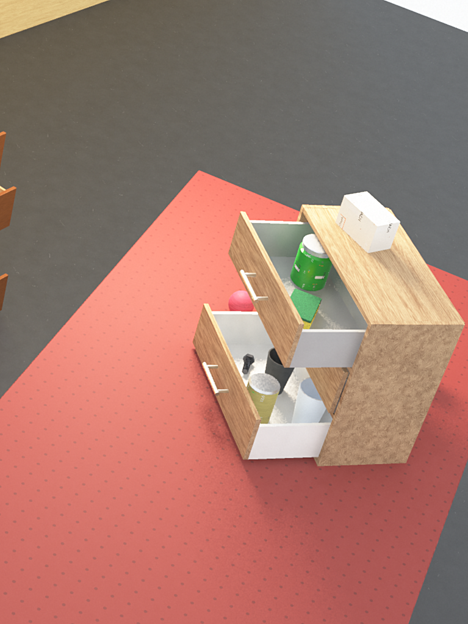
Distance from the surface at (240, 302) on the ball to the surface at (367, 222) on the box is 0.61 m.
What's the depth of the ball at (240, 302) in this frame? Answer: Roughly 4.44 m.
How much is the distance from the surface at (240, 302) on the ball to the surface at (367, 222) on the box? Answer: 0.61 m.
